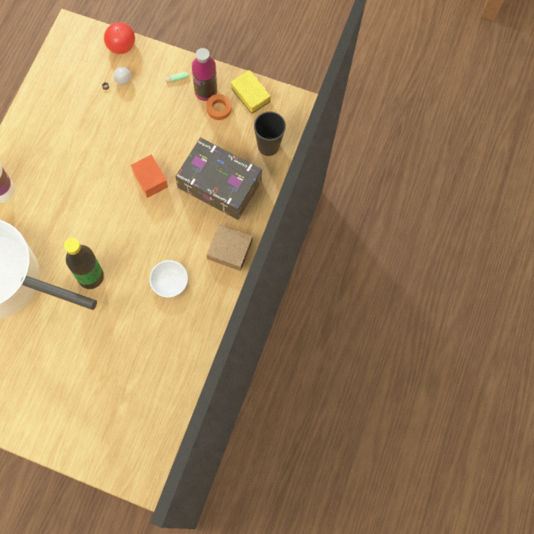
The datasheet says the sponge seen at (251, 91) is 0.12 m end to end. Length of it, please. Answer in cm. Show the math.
True size ≈ 12.0 cm (given)
There's nothing to calculate: the length is 12.0 cm.
